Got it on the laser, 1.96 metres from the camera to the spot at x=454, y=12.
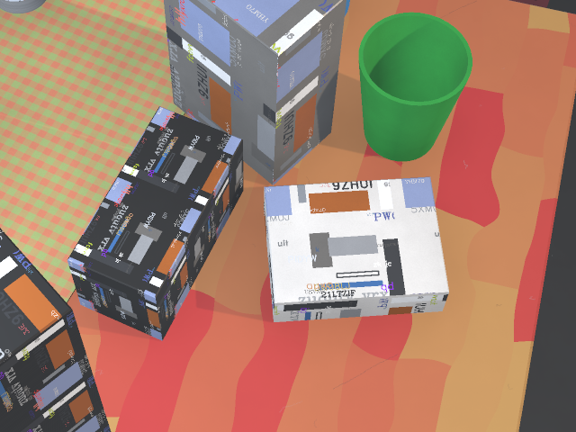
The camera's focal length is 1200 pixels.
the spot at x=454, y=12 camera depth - 1.96 metres.
